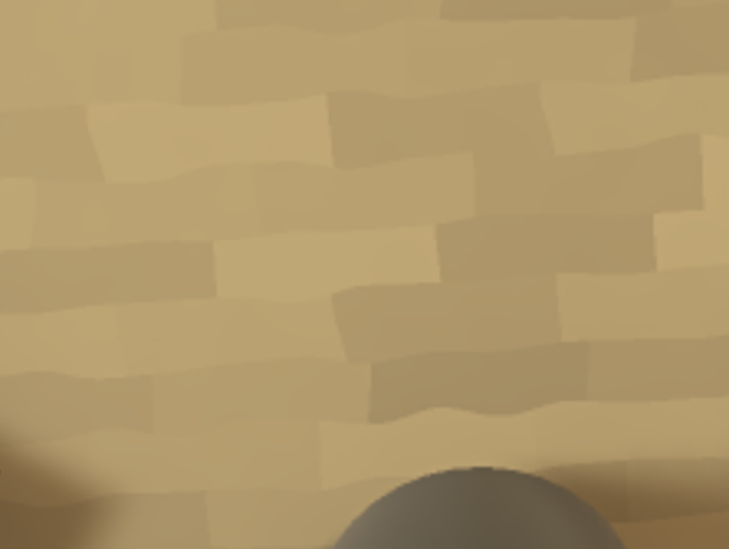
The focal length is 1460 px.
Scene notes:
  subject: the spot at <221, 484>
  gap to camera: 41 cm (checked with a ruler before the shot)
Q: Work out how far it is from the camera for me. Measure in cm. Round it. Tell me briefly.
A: The camera is 41 cm from the spot at <221, 484>.
